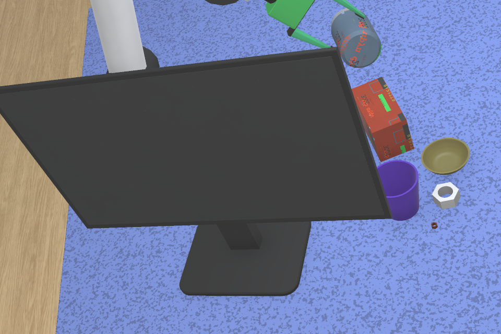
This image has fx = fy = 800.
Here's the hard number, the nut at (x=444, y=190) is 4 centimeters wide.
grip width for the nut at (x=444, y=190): 4 centimeters
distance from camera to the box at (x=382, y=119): 131 centimeters
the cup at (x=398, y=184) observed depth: 127 centimeters
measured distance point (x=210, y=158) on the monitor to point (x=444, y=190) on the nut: 39 centimeters
